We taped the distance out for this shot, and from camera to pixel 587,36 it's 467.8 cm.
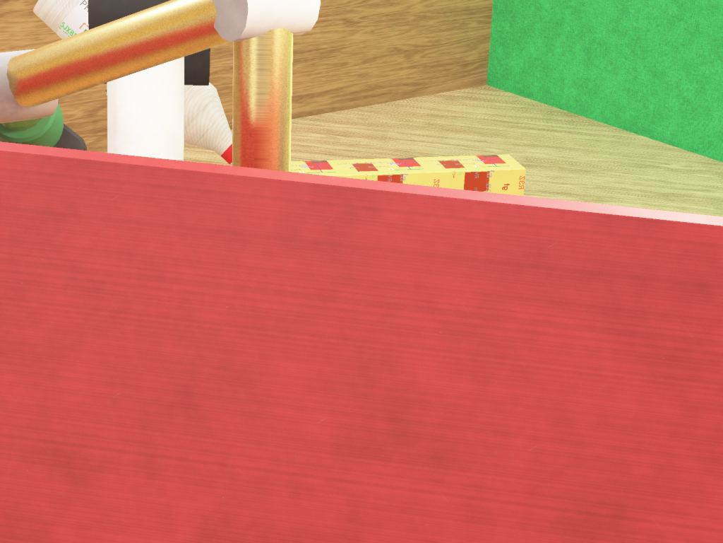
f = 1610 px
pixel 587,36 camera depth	467.8 cm
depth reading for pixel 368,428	97.7 cm
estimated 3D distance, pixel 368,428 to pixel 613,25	377 cm
